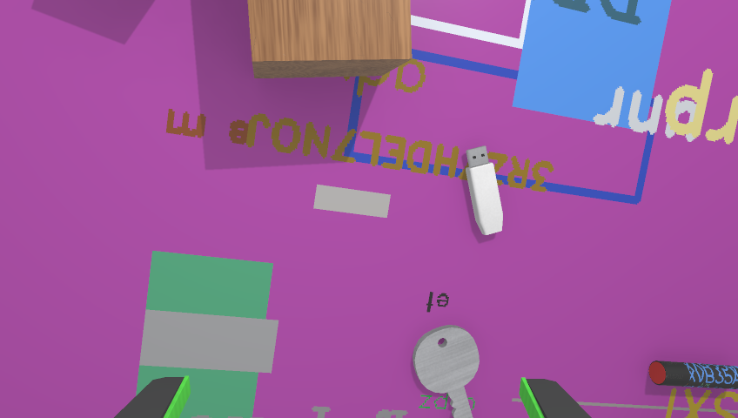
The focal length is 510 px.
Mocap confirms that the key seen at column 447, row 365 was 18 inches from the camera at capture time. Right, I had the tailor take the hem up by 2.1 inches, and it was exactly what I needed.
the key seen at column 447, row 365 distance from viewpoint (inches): 18
